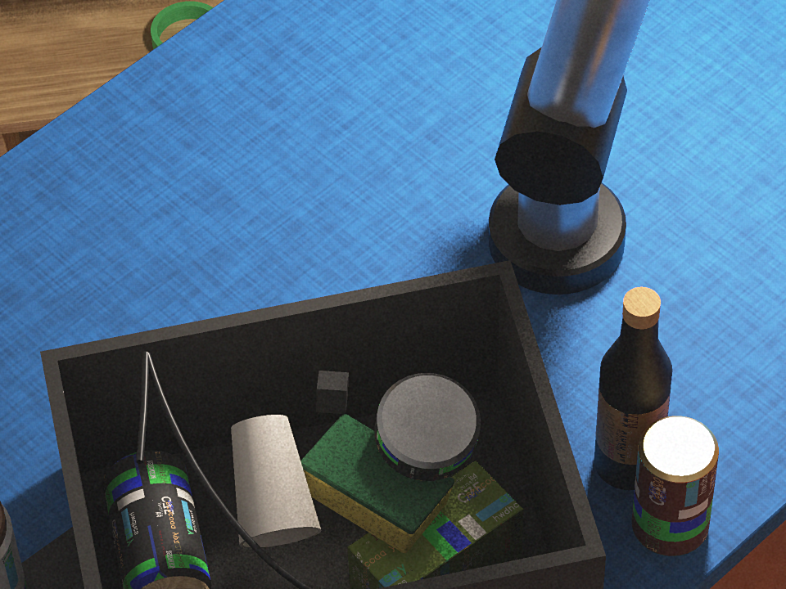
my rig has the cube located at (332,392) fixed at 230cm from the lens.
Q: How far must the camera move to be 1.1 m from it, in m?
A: 1.2 m
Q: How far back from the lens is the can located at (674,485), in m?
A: 2.28 m
